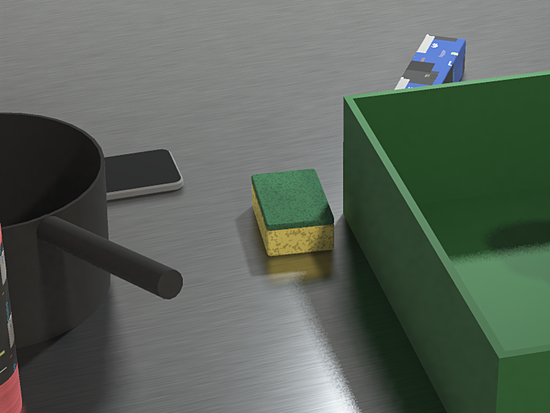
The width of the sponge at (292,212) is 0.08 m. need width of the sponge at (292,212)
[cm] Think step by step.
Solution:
Actual size ≈ 8.0 cm (your figure)
So the width is 8.0 cm.
